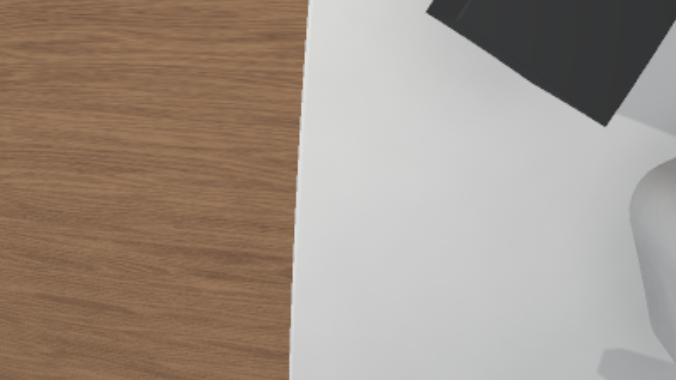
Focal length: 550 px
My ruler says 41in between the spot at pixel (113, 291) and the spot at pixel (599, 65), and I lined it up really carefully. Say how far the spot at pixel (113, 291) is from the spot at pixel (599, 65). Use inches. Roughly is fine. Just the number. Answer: 41
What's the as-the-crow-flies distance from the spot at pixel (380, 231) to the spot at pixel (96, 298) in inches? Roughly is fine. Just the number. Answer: 38
